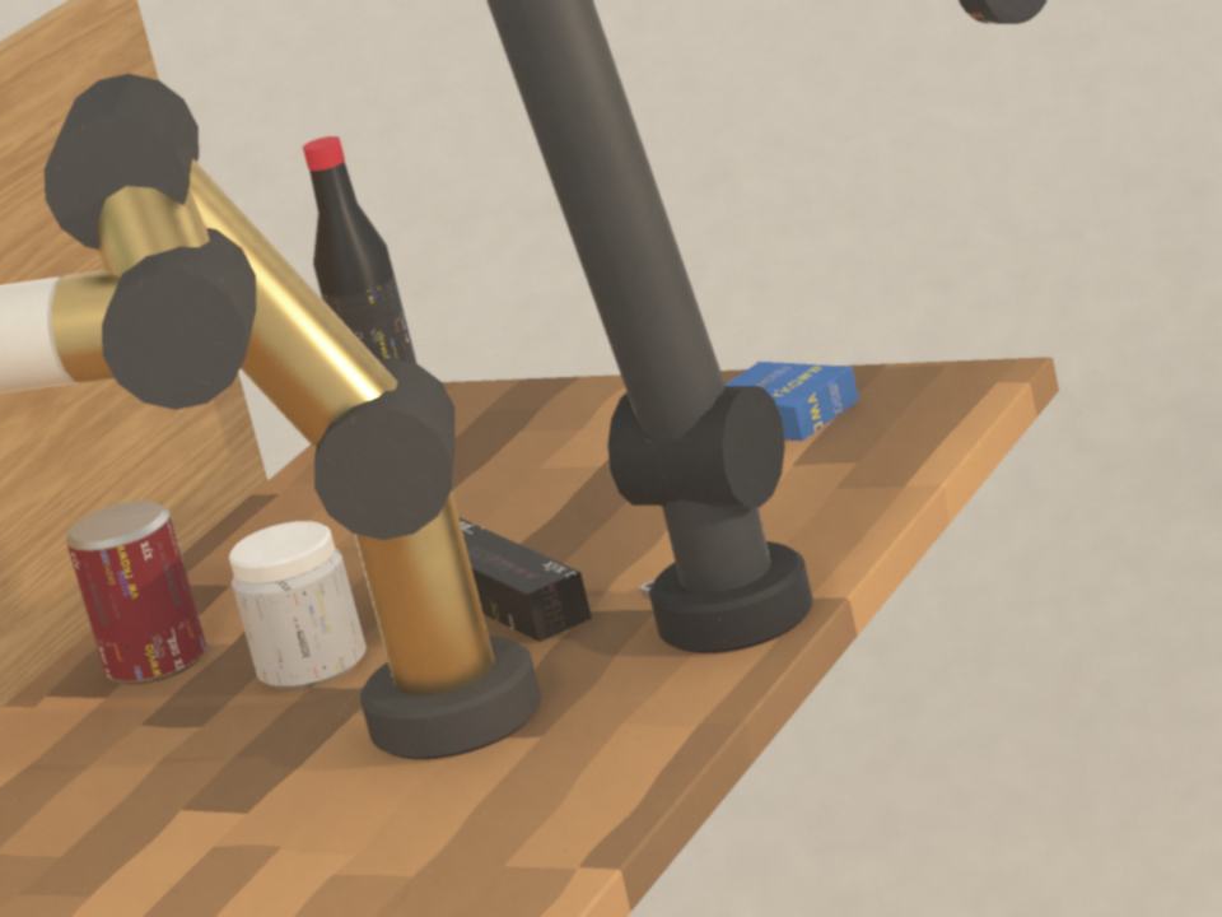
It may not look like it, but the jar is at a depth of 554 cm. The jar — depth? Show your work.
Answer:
Distance = 554.0 cm (given)
No estimate is needed, so the answer is 554.0 cm.
